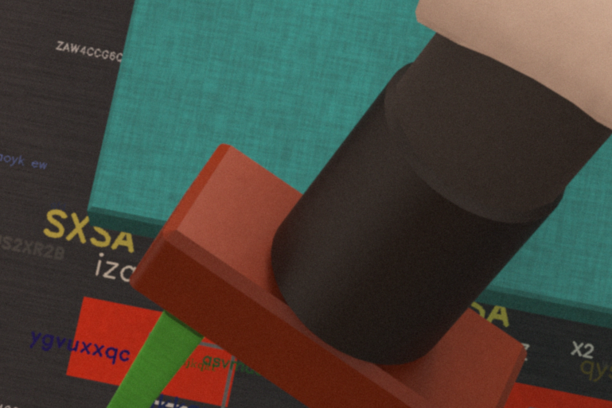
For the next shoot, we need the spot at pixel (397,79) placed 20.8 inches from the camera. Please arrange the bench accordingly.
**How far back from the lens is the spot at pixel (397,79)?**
28.3 inches

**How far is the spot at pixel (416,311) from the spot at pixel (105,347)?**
50.6 inches

